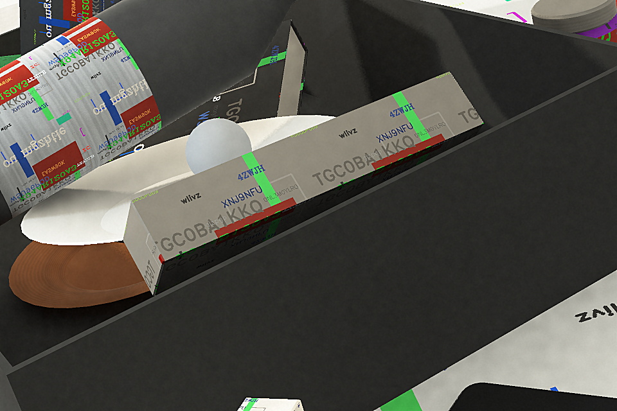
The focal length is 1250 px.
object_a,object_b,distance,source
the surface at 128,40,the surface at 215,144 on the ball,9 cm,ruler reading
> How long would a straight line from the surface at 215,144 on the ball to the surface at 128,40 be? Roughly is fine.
9 cm
